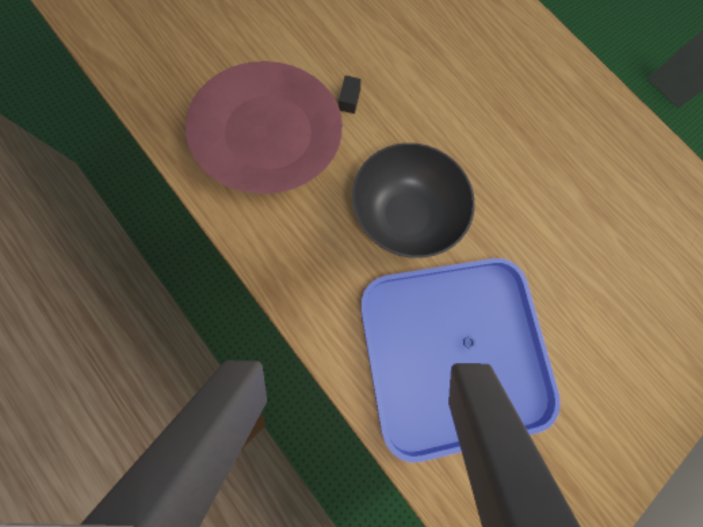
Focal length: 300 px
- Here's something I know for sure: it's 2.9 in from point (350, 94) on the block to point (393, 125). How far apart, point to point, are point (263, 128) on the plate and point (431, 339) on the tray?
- approx. 14.4 in
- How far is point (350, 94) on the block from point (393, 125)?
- 2.9 in
